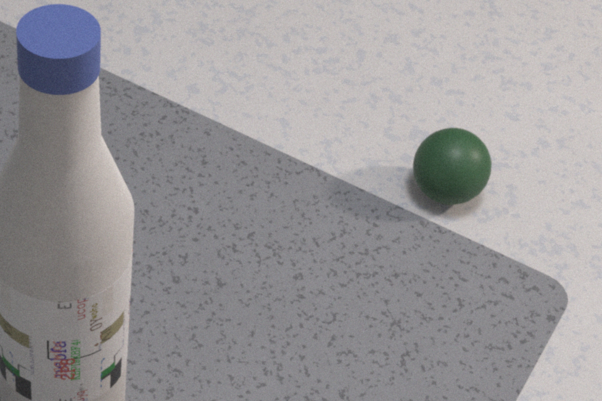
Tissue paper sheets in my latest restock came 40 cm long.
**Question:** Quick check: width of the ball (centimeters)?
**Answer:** About 4.2 cm

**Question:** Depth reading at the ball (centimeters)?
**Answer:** About 71.2 cm

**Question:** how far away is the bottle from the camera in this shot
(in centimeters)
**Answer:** About 51.3 cm

